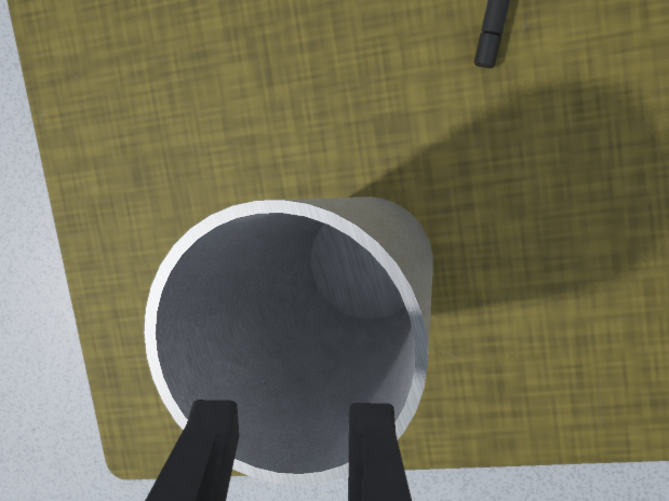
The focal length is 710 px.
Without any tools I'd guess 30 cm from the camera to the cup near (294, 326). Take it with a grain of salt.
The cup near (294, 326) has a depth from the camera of 25 cm.
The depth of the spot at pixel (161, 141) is 29 cm.
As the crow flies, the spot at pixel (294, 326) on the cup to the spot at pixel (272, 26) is 11 cm.
